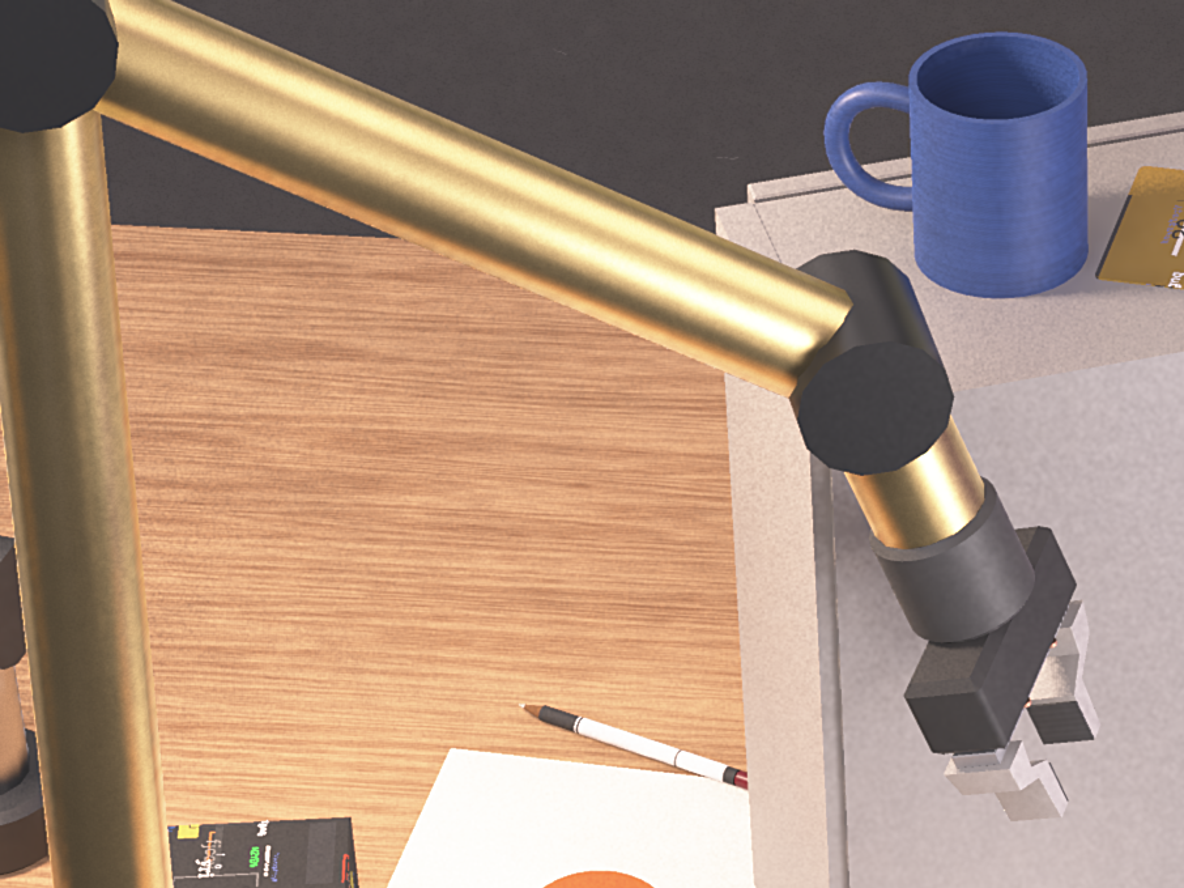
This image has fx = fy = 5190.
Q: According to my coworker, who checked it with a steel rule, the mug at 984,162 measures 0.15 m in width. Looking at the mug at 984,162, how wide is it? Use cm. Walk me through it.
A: Actual size ~ 15.0 cm (as stated)
There's nothing to calculate: the width is 15.0 cm.
